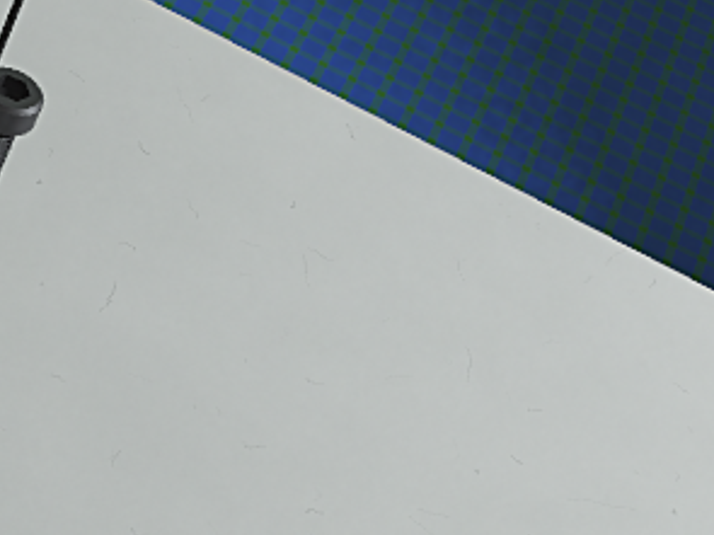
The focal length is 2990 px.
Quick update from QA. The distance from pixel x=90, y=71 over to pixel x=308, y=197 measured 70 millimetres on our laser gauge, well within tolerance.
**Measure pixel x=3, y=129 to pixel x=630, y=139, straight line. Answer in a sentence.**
Measured point to point, pixel x=3, y=129 and pixel x=630, y=139 are 1920 millimetres apart.

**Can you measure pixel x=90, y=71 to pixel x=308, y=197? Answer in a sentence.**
Pixel x=90, y=71 and pixel x=308, y=197 are 70 millimetres apart.

